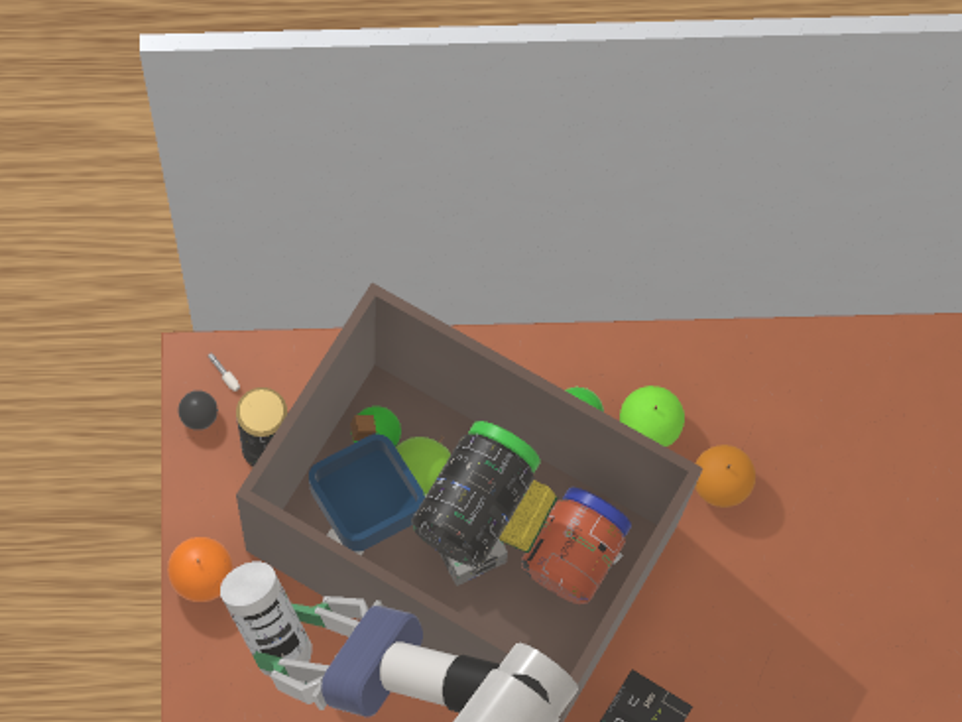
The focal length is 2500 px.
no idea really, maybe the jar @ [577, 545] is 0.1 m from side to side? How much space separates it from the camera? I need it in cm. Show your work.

Real span ~ 7.9 cm
Edge pixels: (544, 526), (610, 565)
Span in the image = sqrt((610 - 544)**2 + (565 - 526)**2) = 77 px
Depth = focal length * real span / span in the image = 2500 * 7.9 / 77 = 256.5 cm
